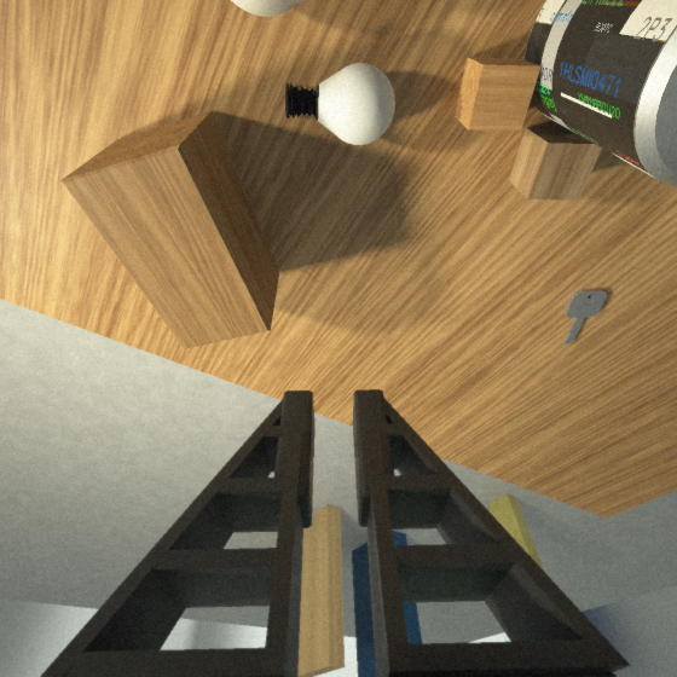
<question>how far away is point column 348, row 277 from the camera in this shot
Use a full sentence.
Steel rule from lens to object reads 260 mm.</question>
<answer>The camera depth at point column 348, row 277 is 260 mm.</answer>
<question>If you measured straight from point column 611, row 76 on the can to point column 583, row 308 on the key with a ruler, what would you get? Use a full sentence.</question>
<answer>The distance from point column 611, row 76 on the can to point column 583, row 308 on the key is 191 mm.</answer>
